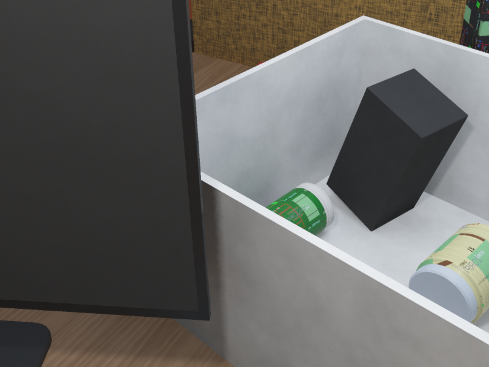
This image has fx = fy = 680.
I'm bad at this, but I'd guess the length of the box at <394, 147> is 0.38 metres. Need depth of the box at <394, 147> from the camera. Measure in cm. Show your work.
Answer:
True size: about 19.0 cm
Edge pixels: (352, 211), (429, 81)
Size in the image = sqrt((429 - 352)^2 + (211 - 81)^2) = 151 px
Depth = focal length * true size / size in the image = 680 * 19.0 / 151 = 85.6 cm
